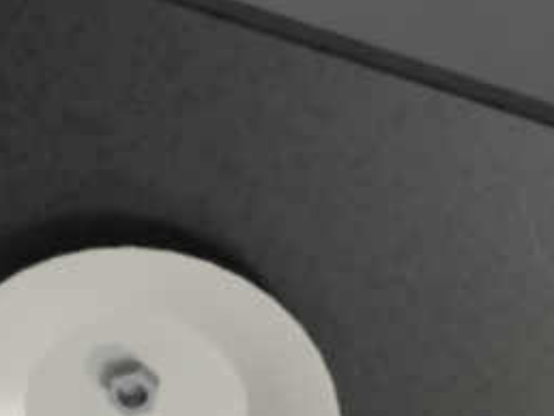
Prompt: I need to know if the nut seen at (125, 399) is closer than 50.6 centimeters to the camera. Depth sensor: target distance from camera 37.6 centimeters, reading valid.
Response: yes

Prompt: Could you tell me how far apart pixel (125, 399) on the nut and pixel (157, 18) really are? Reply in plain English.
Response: 12.1 centimeters

